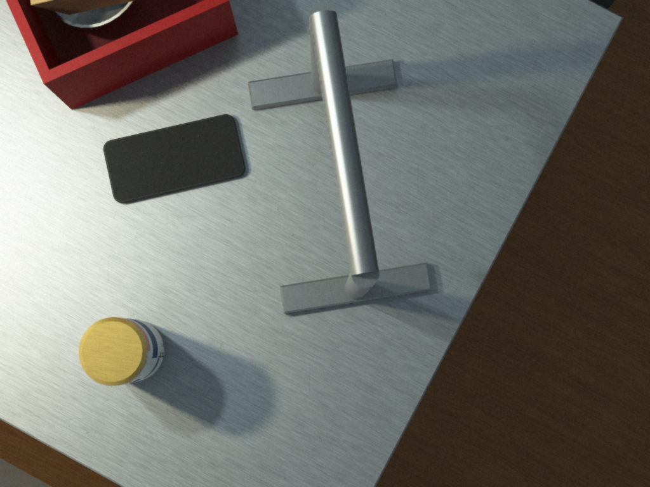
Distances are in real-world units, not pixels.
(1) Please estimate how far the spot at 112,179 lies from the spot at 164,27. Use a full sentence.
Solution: The distance from the spot at 112,179 to the spot at 164,27 is 18.9 cm.
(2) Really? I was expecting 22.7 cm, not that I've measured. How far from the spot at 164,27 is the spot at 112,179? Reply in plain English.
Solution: Straight-line distance, the spot at 112,179 to the spot at 164,27: 18.9 cm.
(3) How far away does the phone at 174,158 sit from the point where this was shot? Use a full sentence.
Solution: Seen from the camera, the phone at 174,158 lies at a depth of 117.1 cm.
